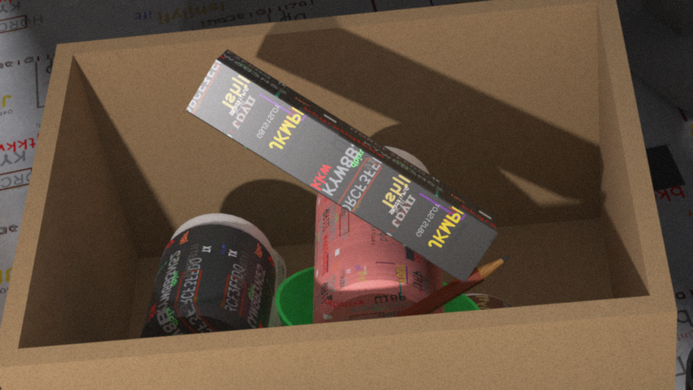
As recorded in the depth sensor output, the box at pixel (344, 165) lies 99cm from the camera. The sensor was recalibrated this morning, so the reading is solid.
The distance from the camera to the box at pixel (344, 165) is 99cm.
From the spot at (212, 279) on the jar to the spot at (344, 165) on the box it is 12.8cm.
